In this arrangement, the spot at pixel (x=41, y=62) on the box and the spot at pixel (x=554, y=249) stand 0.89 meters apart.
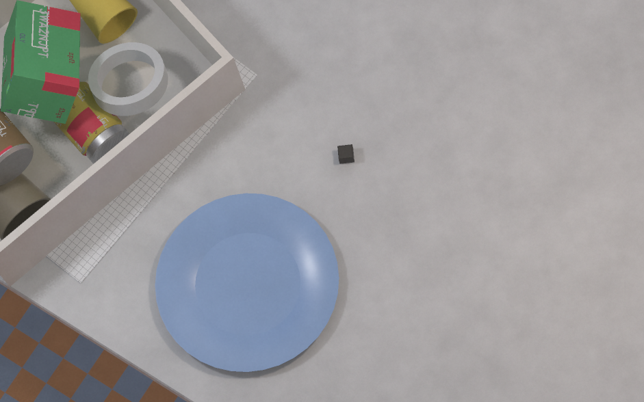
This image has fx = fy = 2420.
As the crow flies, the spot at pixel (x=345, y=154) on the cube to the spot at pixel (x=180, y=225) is 0.3 meters.
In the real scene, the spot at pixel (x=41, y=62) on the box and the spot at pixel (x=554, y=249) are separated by 0.89 meters, point to point.
